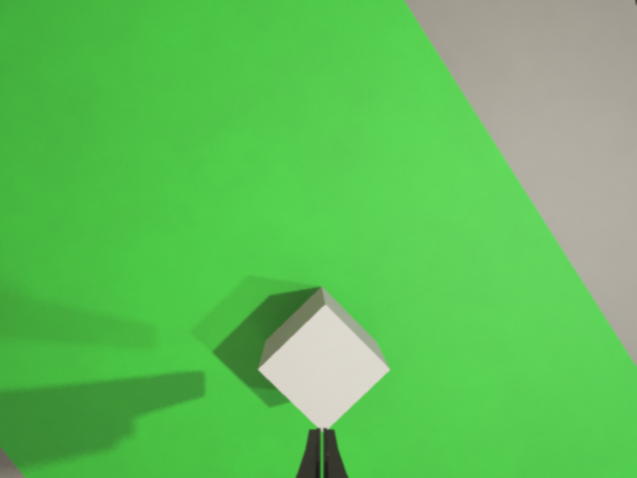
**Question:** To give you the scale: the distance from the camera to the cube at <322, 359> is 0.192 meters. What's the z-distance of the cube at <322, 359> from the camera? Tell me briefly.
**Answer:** In camera coordinates, the cube at <322, 359> has a depth of 0.192 meters.

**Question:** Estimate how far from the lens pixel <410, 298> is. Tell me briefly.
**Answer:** Seen from the camera, pixel <410, 298> lies at a depth of 0.23 meters.

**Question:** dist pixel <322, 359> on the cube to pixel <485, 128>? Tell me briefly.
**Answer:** Measured point to point, pixel <322, 359> on the cube and pixel <485, 128> are 0.133 meters apart.

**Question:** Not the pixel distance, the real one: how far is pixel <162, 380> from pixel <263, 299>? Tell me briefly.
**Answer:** The direct distance between pixel <162, 380> and pixel <263, 299> works out to 0.064 meters.

